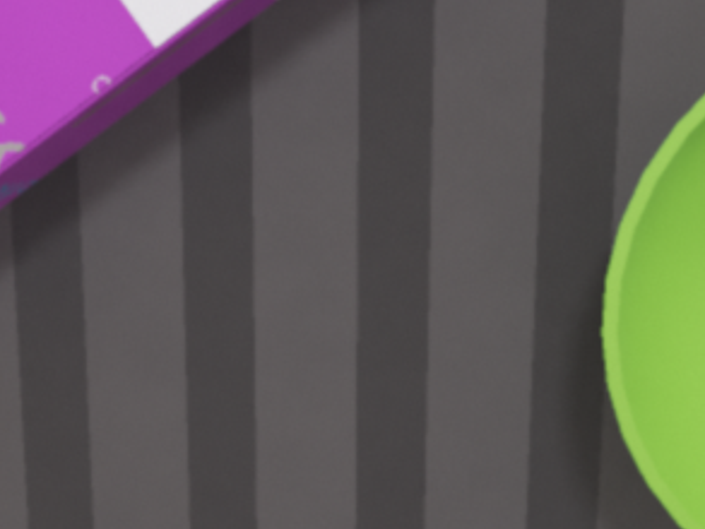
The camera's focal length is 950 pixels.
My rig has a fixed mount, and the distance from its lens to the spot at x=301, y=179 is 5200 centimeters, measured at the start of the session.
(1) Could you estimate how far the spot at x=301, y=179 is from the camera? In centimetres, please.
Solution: It looks closer to 23.8 centimeters, so I'd double-check that 5200 centimeters.
